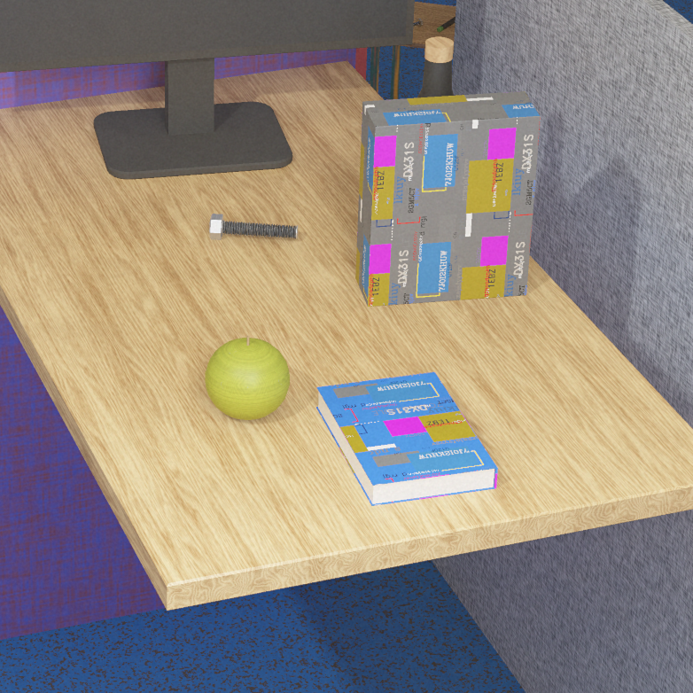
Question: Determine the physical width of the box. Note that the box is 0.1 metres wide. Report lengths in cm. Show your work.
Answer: True span ≈ 10.0 cm, as given
Answer: 10.0 cm
